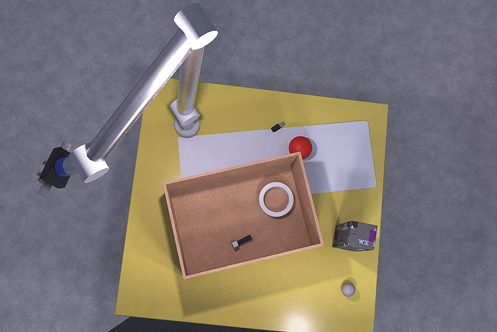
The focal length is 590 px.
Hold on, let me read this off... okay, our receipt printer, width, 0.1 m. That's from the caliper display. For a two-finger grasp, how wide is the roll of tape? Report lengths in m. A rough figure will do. 0.1 m
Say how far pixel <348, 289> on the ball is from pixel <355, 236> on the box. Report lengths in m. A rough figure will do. 0.2 m
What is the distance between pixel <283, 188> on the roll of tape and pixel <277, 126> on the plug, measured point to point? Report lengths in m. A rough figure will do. 0.2 m
